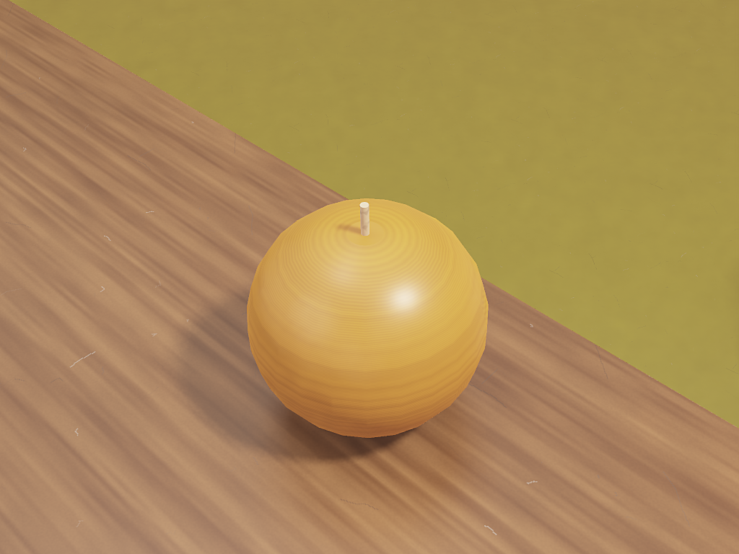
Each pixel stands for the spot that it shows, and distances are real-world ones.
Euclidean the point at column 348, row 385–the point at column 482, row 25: 80 inches.
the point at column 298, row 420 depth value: 11 inches.
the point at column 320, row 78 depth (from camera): 78 inches.
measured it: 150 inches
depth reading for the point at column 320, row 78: 150 inches.
